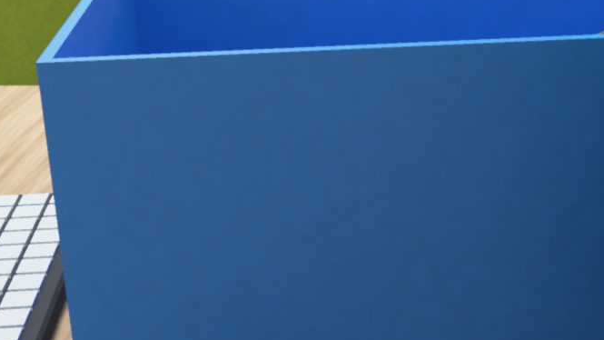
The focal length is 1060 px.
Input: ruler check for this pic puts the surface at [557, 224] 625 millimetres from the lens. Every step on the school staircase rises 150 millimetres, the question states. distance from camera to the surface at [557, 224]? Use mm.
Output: It's 625 millimetres.
